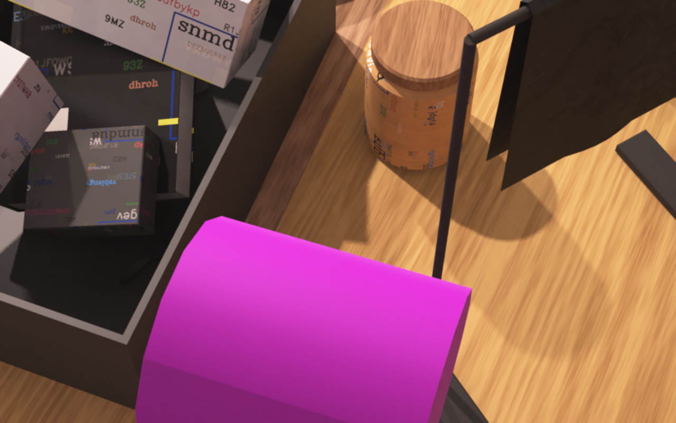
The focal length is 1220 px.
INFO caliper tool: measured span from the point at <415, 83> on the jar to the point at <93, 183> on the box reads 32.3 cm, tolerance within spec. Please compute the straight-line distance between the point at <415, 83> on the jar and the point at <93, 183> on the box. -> It comes to 32.3 cm.
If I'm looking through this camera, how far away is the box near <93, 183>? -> 114.7 cm.
